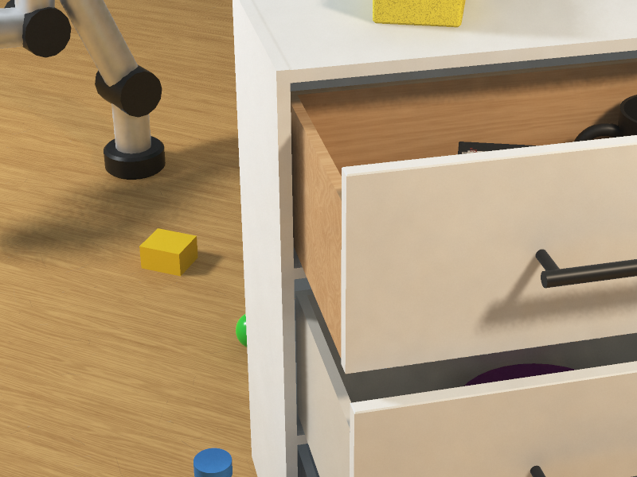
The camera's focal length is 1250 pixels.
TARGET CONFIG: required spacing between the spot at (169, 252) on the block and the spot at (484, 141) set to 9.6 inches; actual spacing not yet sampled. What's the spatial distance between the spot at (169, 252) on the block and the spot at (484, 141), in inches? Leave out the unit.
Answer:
26.3
